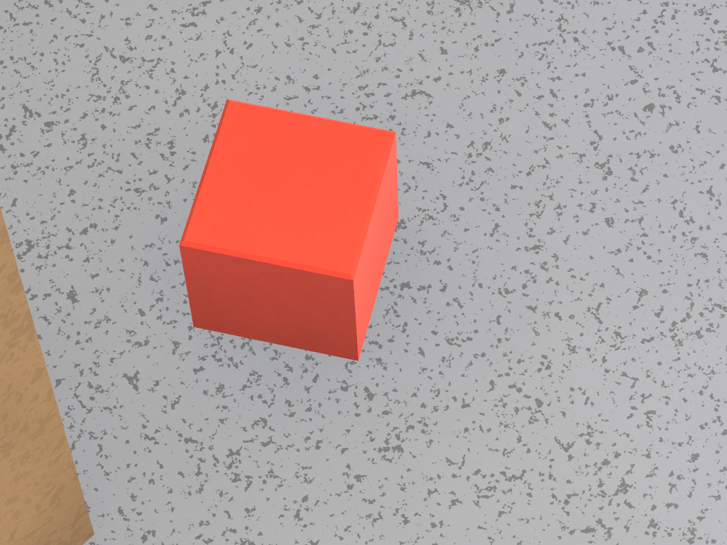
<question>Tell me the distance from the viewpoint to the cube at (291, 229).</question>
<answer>0.476 meters</answer>
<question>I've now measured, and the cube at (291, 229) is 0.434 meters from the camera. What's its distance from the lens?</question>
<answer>0.434 meters</answer>
